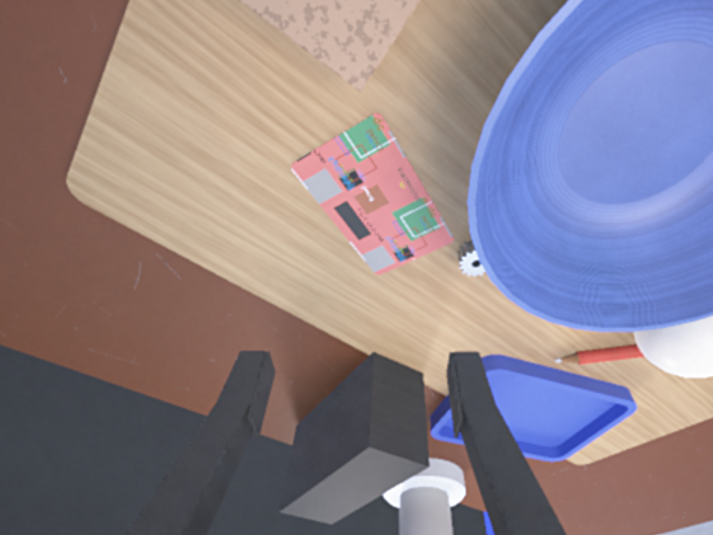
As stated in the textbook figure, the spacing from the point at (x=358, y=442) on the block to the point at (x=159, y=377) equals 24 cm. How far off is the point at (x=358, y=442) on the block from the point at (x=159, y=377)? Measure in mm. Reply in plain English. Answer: Going straight from the point at (x=358, y=442) on the block to the point at (x=159, y=377) covers 240 millimeters.
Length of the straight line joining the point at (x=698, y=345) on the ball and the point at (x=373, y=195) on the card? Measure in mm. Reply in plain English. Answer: The direct distance between the point at (x=698, y=345) on the ball and the point at (x=373, y=195) on the card works out to 253 millimeters.
